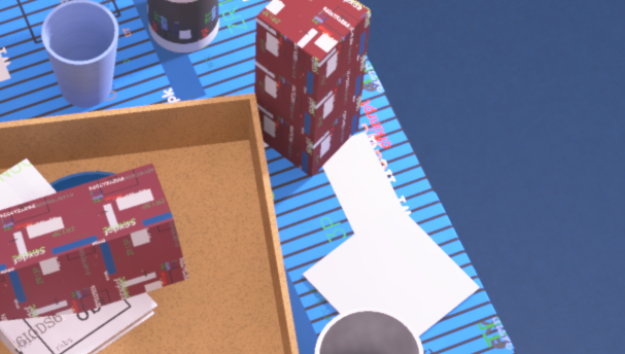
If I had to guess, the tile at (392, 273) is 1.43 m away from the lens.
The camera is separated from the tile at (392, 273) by 1.91 m.
